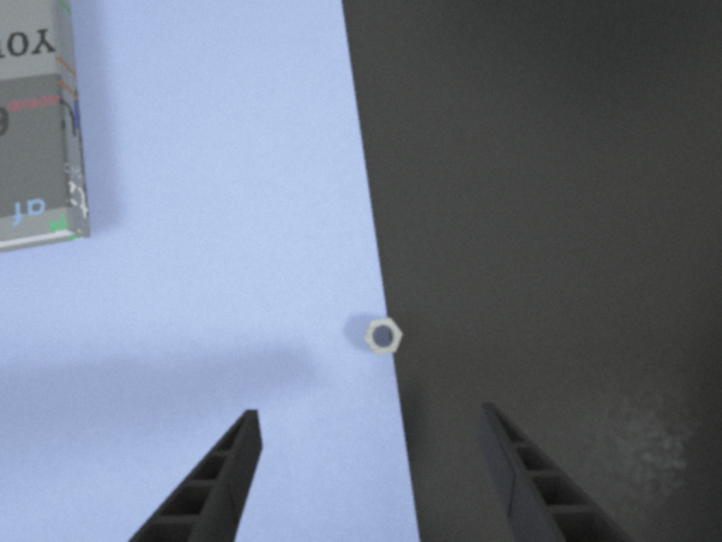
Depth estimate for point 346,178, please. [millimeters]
167 millimeters
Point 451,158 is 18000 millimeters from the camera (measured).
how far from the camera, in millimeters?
About 174 millimeters, going by the photo. Is 18000 millimeters a typo?
